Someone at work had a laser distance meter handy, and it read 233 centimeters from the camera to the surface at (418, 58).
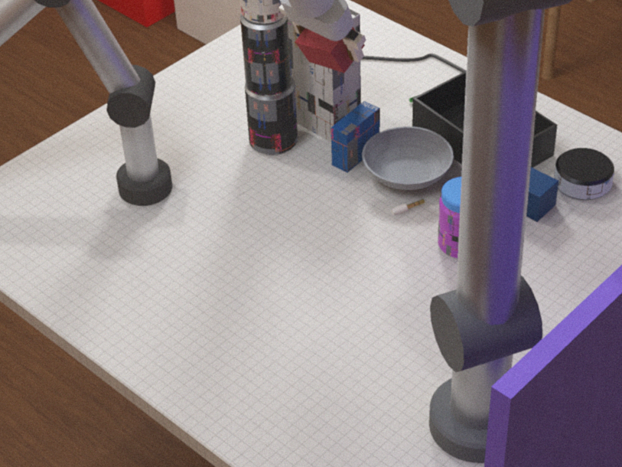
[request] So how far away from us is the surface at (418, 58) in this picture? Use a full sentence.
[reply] The camera is separated from the surface at (418, 58) by 233 centimeters.
